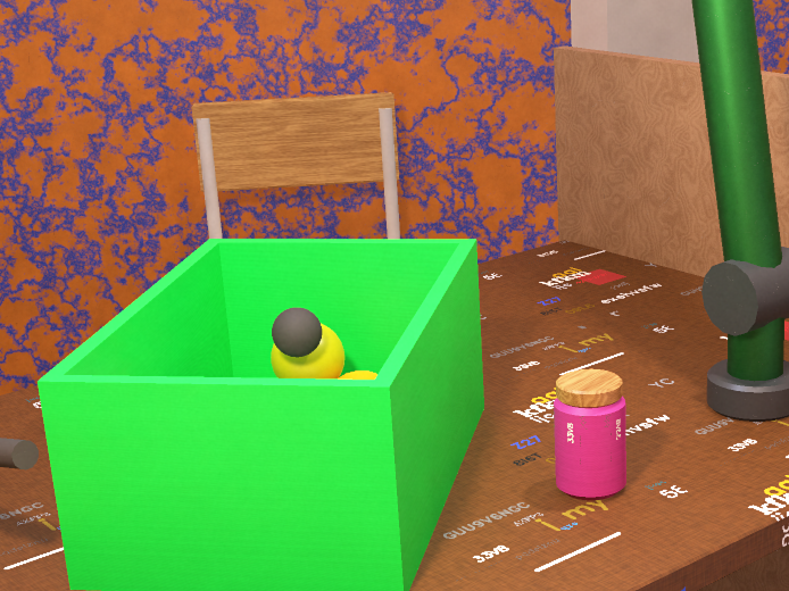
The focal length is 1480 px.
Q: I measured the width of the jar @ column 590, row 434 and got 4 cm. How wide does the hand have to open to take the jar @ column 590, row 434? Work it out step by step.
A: Real size ≈ 4.0 cm (from the question)
No estimate is needed, so the answer is 4.0 cm.
